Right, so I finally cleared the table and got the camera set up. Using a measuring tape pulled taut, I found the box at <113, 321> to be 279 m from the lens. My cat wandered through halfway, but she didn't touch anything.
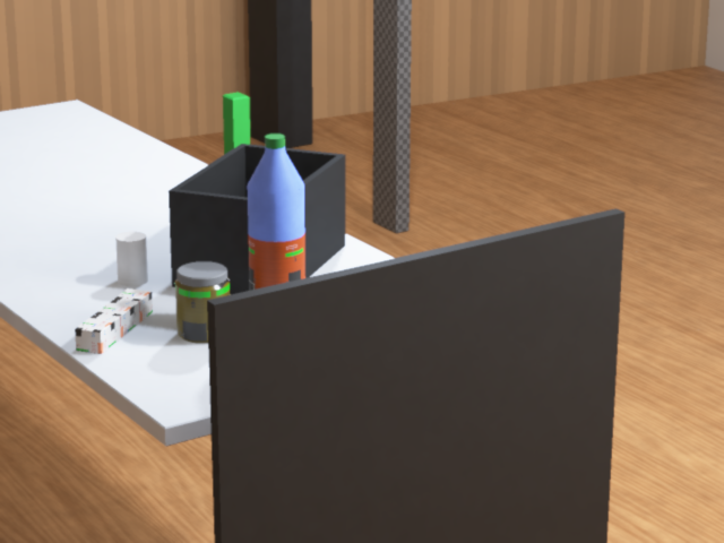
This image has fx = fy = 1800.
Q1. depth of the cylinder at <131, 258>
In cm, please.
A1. 302 cm.

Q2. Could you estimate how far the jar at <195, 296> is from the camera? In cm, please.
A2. 277 cm.

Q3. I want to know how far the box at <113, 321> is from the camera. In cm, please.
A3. That 279 m doesn't fit this picture. I'd estimate 279 cm.

